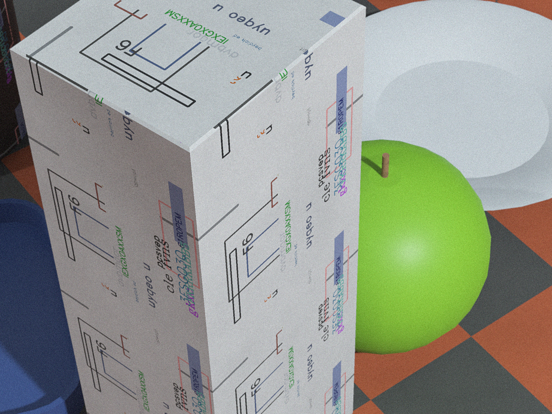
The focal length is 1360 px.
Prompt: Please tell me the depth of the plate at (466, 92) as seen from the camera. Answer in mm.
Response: Around 623 mm

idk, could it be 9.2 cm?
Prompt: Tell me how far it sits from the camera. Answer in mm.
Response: Around 623 mm

